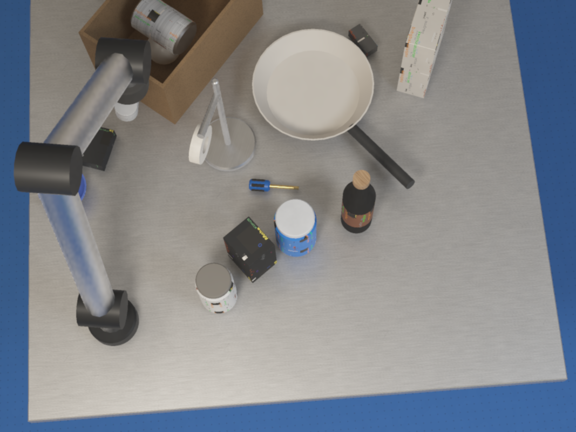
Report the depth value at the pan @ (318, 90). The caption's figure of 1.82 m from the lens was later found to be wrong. 2.07 m
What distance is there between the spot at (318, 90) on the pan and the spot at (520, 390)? 1.11 m
